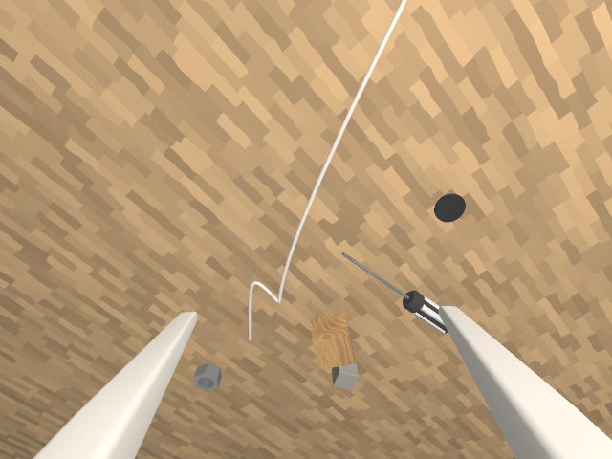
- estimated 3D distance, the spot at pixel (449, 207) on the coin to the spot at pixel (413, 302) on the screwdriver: 89mm
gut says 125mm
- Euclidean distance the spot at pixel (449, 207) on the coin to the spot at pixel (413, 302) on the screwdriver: 89mm
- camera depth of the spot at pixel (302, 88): 211mm
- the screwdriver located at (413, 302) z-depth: 263mm
